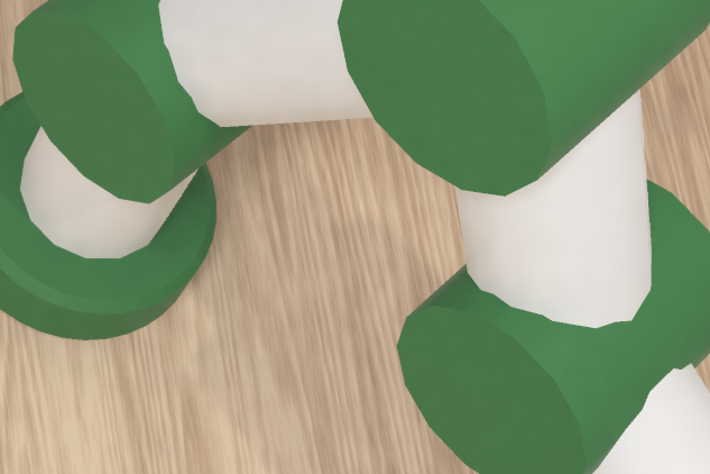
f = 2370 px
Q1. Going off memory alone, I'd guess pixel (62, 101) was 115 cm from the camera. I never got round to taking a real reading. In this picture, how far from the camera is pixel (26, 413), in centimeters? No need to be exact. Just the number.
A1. 93

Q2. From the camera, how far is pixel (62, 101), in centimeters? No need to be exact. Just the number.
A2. 83

